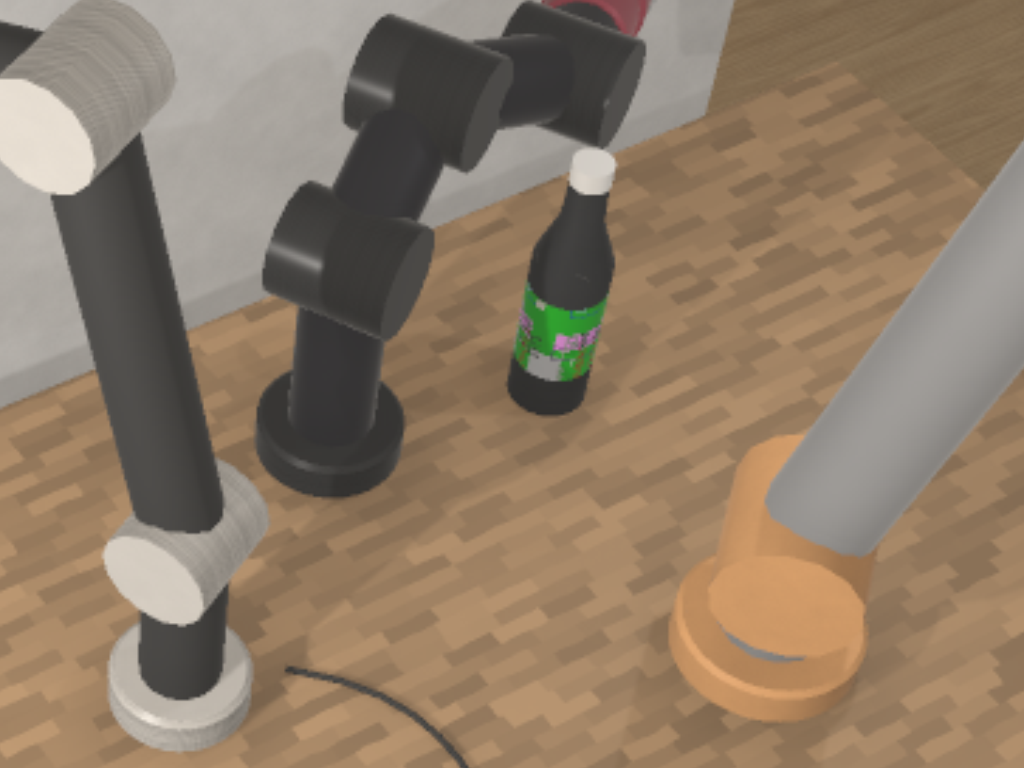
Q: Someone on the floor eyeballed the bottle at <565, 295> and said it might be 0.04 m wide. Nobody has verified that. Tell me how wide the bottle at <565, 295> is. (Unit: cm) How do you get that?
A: Depth: about 174.5 cm
Opposite edges: (528, 273), (608, 289)
Size in the image = sqrt((608 - 528)^2 + (289 - 273)^2) = 82 px
Focal length: about 2430 px
Real size = depth * size in the image / focal length = 174.5 * 82 / 2430 = 5.9 cm
